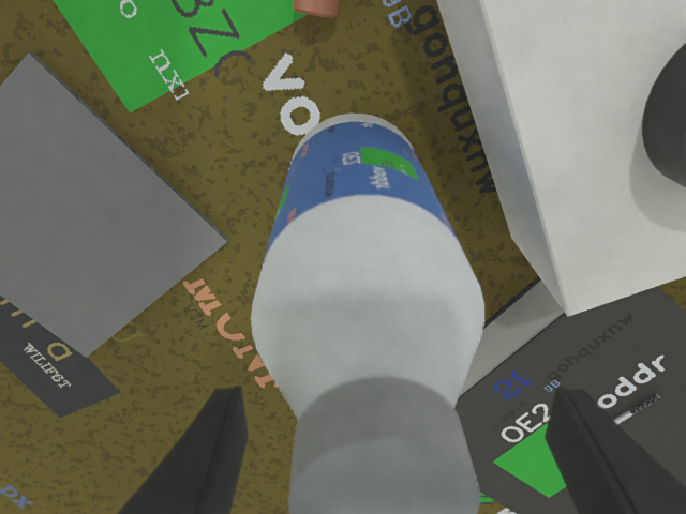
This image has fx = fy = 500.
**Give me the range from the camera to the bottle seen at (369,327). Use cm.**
9.1

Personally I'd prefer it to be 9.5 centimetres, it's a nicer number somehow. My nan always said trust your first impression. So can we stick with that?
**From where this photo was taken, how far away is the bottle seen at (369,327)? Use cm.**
9.1

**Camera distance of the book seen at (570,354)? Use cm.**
22.1

